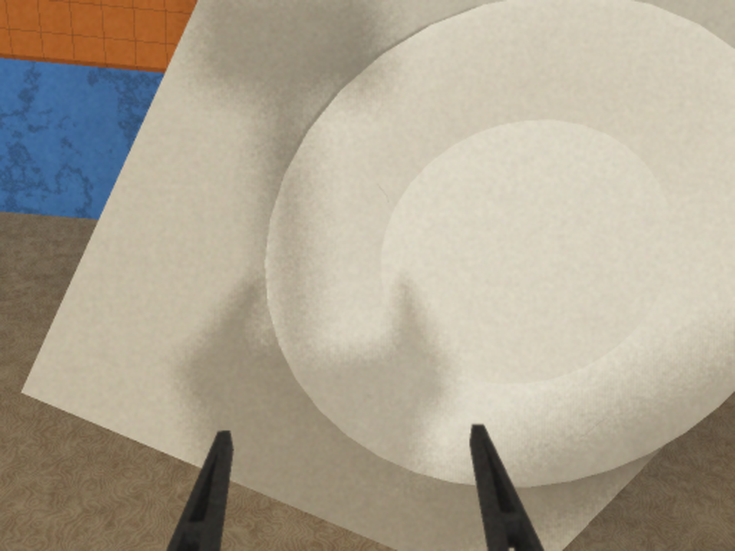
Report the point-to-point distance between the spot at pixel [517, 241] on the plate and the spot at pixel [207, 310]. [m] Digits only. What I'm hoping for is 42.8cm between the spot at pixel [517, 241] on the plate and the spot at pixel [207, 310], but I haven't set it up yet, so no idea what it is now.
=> 0.123
